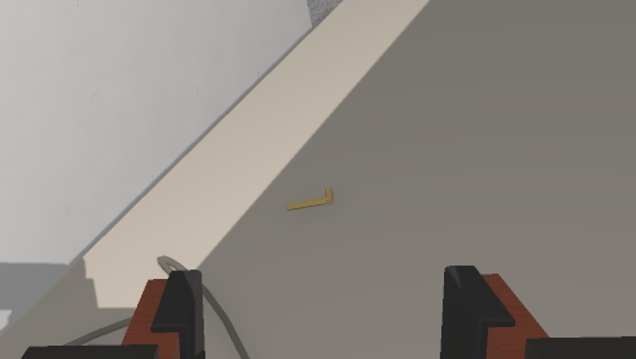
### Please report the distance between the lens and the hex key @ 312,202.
~521 mm.

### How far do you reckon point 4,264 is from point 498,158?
~624 mm.

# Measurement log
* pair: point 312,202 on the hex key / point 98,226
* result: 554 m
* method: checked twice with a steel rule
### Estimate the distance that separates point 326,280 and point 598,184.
~191 mm.

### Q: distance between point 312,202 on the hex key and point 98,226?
I think there's been a mix-up: it looks like 554 mm, not 554 m.

